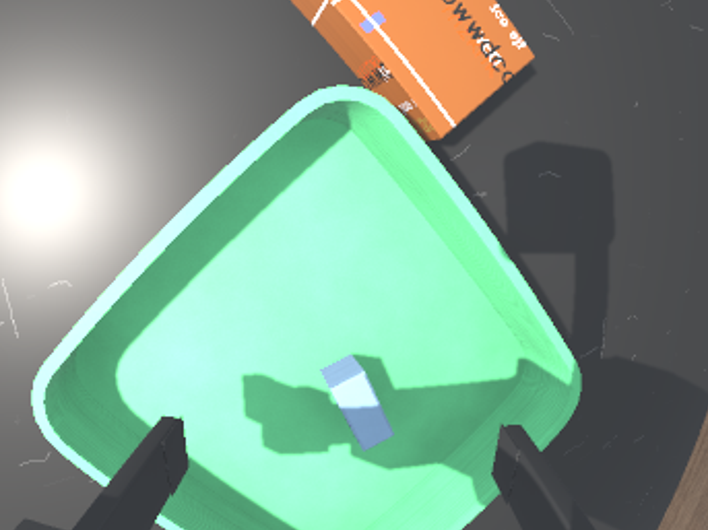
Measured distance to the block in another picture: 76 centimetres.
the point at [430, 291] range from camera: 22 centimetres
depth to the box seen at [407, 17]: 17 centimetres
